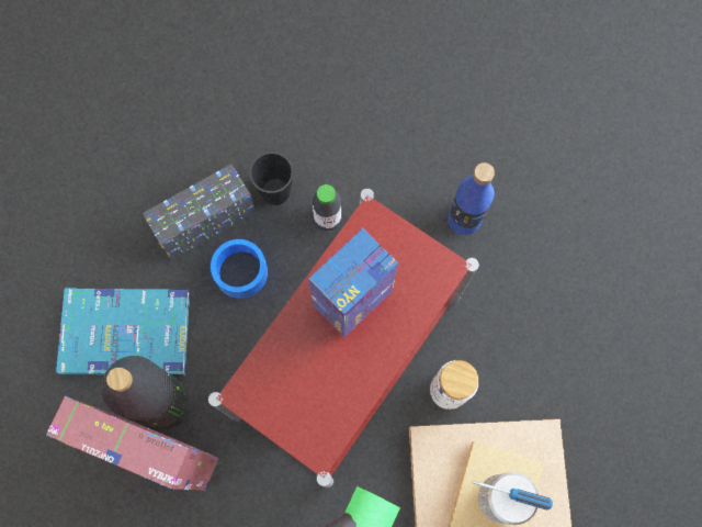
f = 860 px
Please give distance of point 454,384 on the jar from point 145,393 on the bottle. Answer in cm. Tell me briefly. Around 46.4 centimeters.
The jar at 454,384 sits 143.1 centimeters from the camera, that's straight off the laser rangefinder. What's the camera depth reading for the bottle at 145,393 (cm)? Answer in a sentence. The camera is 129.3 centimeters from the bottle at 145,393.
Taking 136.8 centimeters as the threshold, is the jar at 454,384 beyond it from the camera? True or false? True.
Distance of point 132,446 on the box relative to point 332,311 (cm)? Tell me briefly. Straight line: 35 centimeters.
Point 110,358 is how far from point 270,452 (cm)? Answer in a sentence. It comes to 33.7 centimeters.
